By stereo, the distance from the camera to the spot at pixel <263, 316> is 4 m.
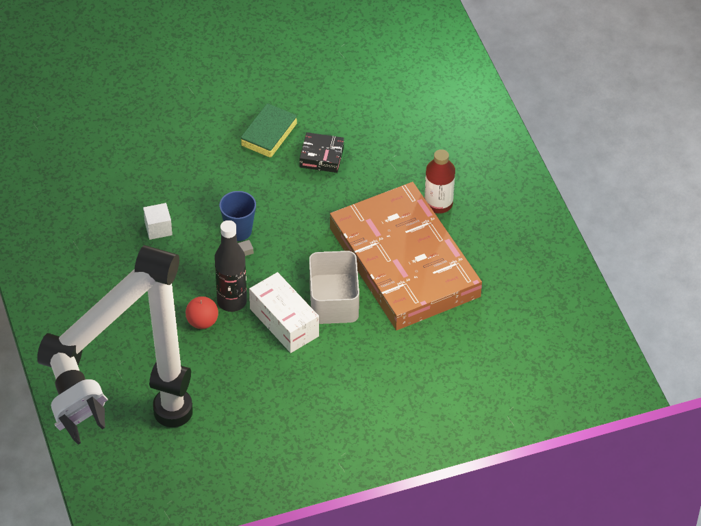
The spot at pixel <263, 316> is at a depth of 4 m.
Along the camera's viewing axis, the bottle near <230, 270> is 3.95 m out.
